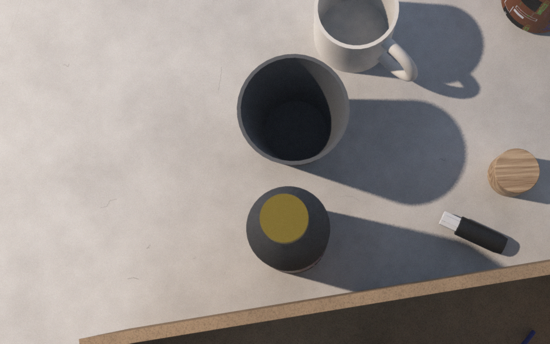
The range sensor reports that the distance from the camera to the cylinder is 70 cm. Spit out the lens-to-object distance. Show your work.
Depth ≈ 70.0 cm (from the question)
No estimate is needed, so the answer is 70.0 cm.
